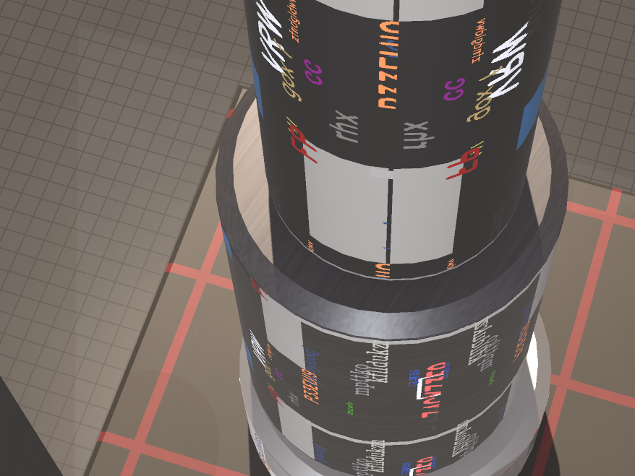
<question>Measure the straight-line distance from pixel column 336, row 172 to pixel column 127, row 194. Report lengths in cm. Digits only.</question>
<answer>105.4</answer>
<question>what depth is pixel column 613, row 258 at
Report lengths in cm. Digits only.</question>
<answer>47.5</answer>
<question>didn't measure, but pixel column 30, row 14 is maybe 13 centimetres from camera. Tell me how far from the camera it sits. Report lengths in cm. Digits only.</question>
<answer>139.3</answer>
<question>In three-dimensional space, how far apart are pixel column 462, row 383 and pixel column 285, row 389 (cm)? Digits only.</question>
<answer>4.6</answer>
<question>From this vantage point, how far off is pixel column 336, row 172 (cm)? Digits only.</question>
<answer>27.5</answer>
